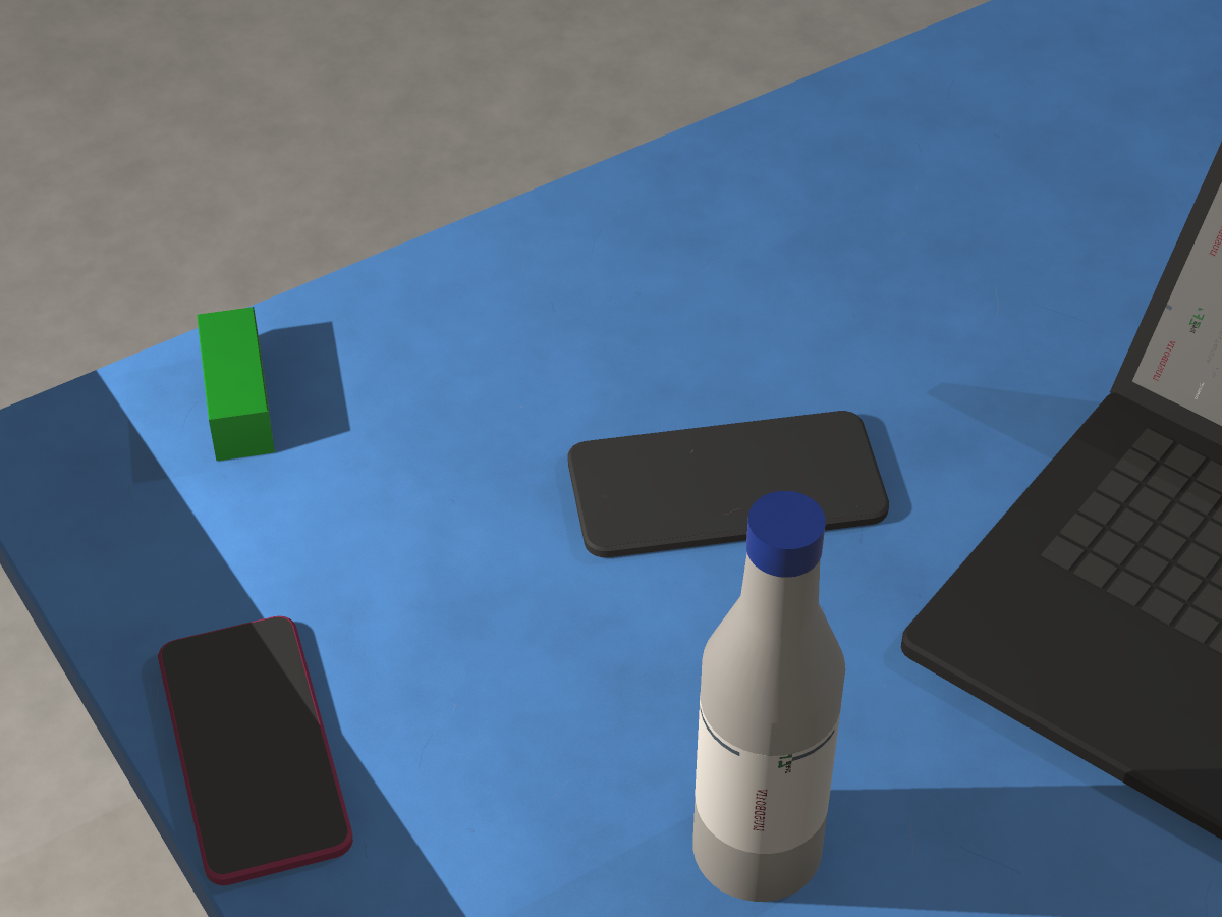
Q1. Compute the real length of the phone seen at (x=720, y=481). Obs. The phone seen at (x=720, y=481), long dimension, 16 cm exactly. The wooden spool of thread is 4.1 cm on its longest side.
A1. 16 cm.

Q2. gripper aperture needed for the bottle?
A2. 5.8 cm wide.

